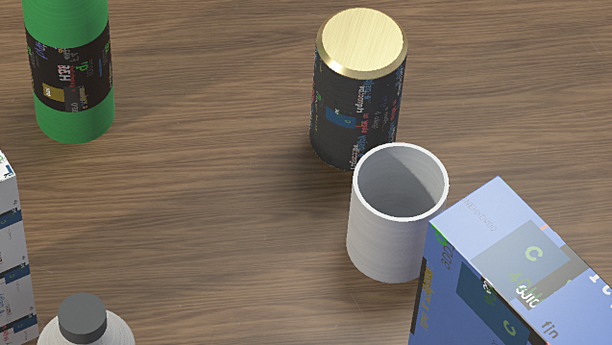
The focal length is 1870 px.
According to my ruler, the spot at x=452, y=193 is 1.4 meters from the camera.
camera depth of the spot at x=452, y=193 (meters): 1.4
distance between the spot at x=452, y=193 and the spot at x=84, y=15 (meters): 0.308
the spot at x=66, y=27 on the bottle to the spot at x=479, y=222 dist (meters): 0.339
